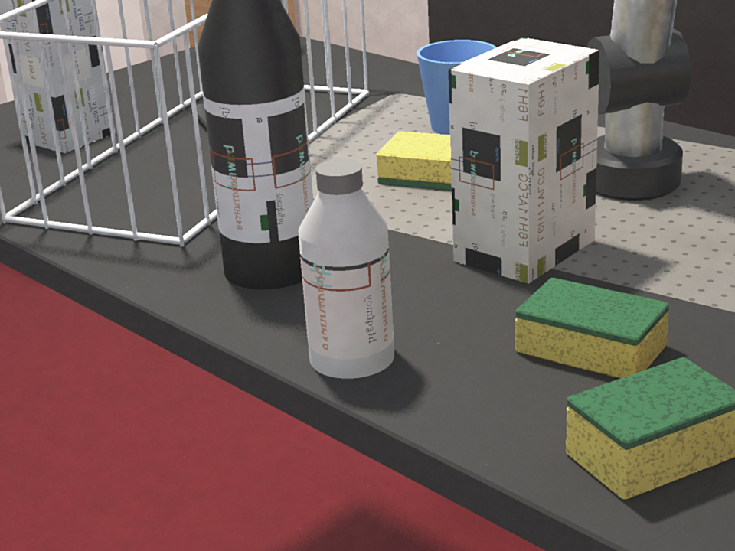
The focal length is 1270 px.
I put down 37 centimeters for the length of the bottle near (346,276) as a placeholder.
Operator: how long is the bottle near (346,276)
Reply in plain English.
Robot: I'd say 15 centimeters.
